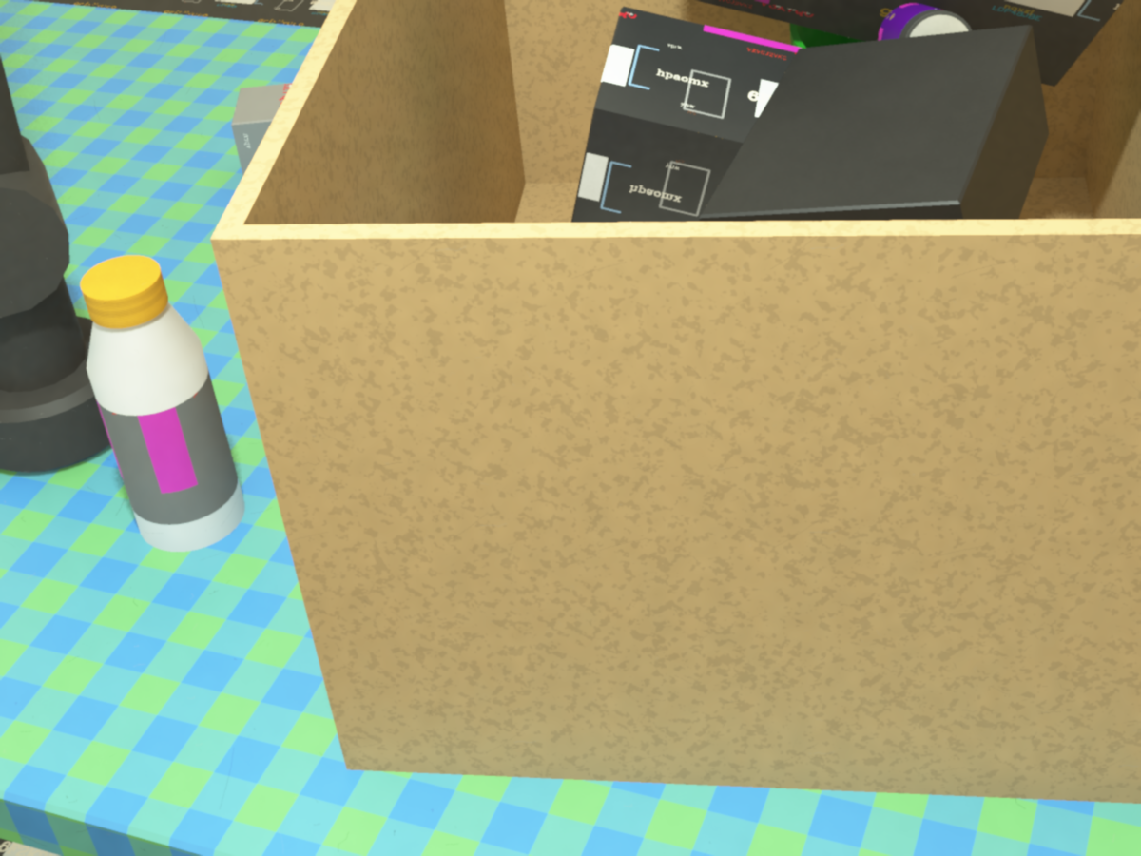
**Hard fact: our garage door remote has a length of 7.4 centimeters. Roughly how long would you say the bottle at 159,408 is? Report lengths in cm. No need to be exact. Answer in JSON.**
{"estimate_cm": 13}

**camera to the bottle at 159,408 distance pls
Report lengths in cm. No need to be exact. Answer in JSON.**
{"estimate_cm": 65}

